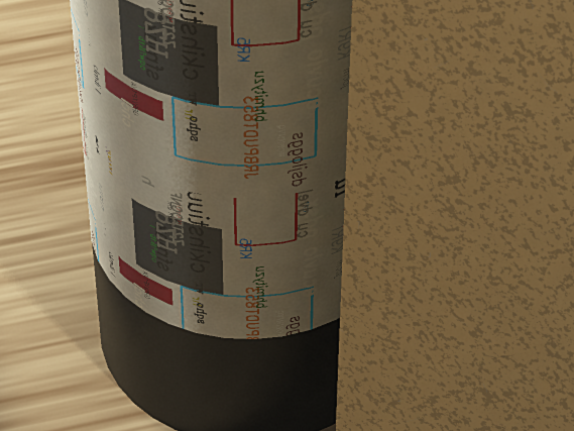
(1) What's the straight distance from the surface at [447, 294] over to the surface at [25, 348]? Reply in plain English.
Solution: Taking depth into account, the surface at [447, 294] and the surface at [25, 348] are 17 centimeters apart.
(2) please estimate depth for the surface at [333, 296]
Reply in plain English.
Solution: In camera coordinates, the surface at [333, 296] has a depth of 47 centimeters.
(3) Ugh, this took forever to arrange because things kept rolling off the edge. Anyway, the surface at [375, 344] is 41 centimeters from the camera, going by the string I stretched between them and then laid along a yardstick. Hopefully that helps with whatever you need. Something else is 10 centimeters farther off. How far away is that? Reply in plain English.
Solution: That would be 51 centimeters.
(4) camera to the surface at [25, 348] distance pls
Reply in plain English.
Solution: Relative to the camera, the surface at [25, 348] sits at a depth of 52 centimeters.
